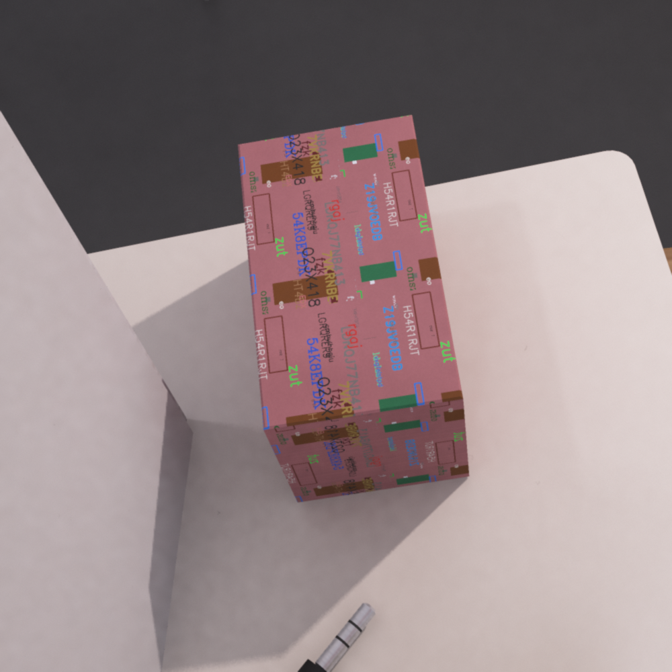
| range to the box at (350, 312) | 42.3 cm |
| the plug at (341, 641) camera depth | 43.7 cm |
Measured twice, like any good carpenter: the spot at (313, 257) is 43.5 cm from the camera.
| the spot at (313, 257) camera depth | 43.5 cm |
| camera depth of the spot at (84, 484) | 36.7 cm |
